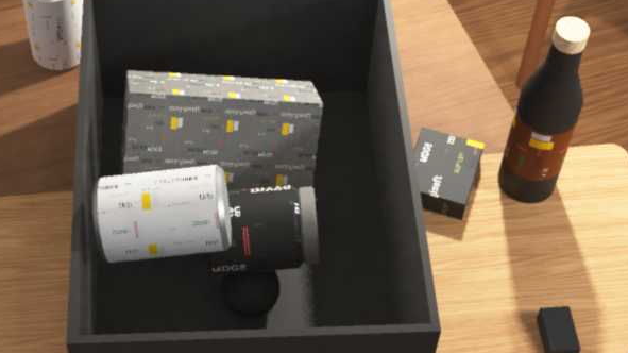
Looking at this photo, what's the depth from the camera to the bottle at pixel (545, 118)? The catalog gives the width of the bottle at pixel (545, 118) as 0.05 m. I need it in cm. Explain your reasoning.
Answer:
Real size = 5.0 cm, as given
Edges: (518, 100), (577, 119)
Size in the image = √((577 - 518)² + (119 - 100)²) = 62 px
Focal length ≈ 1310 px
Distance from the camera = focal length × real size / size in the image = 1310 × 5.0 / 62 = 105.6 cm
